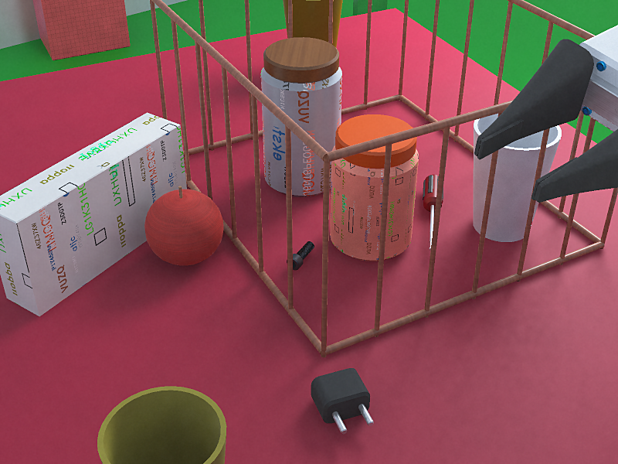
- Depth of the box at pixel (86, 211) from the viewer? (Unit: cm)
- 65.6 cm.
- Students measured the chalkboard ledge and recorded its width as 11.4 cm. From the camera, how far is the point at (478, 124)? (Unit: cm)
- 70.6 cm.
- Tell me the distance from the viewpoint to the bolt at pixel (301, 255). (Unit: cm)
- 70.2 cm.
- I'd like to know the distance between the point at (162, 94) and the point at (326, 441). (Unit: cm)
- 38.9 cm.
